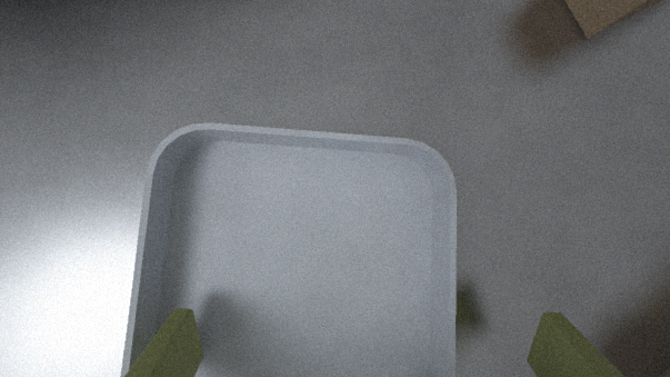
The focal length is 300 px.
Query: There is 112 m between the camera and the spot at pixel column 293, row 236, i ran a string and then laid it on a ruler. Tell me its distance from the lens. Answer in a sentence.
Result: It looks closer to 112 millimeters, so I'd double-check that 112 m.
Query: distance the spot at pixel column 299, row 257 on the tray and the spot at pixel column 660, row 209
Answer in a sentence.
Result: I'd say 155 millimeters.
